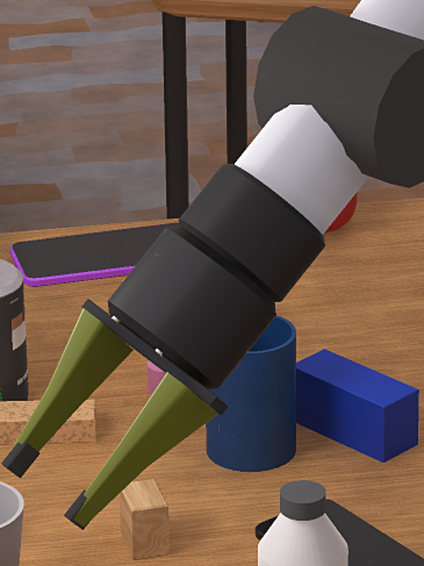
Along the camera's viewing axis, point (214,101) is 15 feet out.
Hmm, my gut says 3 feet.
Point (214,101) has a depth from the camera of 15 feet.
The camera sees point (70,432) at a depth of 8 feet.
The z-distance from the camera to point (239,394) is 7 feet.
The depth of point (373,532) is 7 feet.
